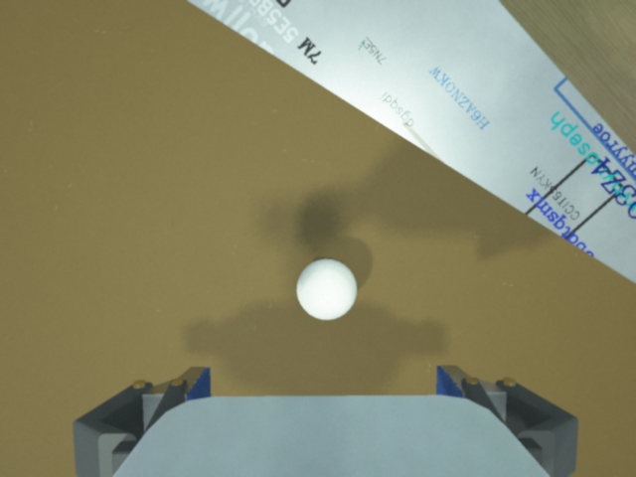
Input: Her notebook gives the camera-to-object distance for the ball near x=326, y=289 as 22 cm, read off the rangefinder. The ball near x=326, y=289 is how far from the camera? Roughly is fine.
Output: 22 cm
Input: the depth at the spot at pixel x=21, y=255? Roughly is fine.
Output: 26 cm
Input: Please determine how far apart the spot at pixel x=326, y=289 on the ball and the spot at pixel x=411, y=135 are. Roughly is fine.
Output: 12 cm
